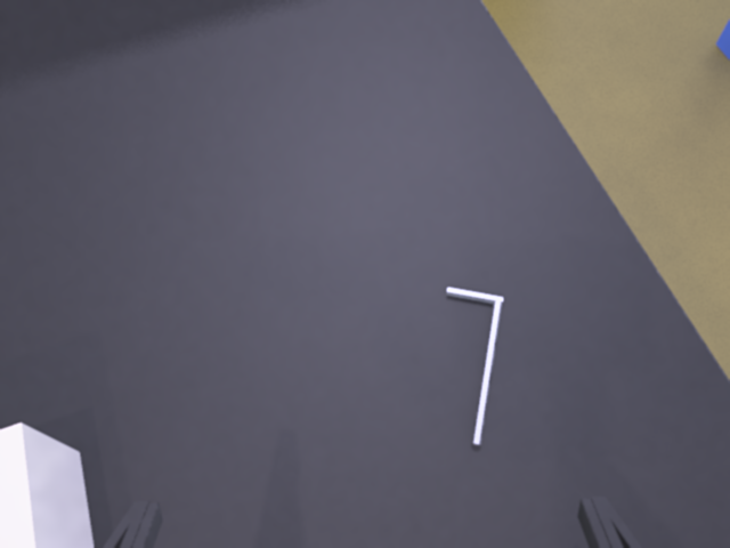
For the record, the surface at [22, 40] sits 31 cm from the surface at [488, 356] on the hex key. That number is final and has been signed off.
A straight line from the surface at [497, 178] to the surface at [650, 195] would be 109.7 cm long.
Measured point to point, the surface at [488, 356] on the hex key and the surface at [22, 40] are 31 cm apart.
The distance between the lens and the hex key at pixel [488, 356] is 26.9 cm.
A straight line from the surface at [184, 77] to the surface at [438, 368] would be 20.7 cm long.
